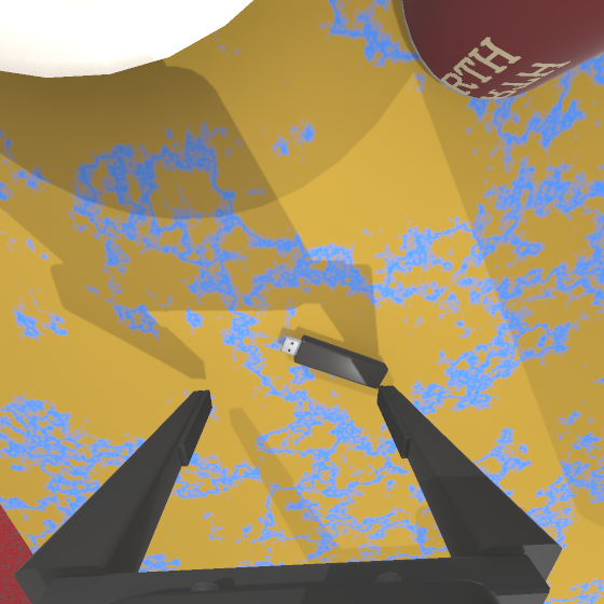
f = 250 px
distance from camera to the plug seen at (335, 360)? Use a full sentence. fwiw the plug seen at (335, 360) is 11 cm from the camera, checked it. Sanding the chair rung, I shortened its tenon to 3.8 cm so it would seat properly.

The distance between the lens and the plug seen at (335, 360) is 11 cm.

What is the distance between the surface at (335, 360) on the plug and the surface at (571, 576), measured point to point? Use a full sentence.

Between the surface at (335, 360) on the plug and the surface at (571, 576), the distance is 25.7 cm.

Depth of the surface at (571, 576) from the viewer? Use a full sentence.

In camera coordinates, the surface at (571, 576) has a depth of 18.2 cm.

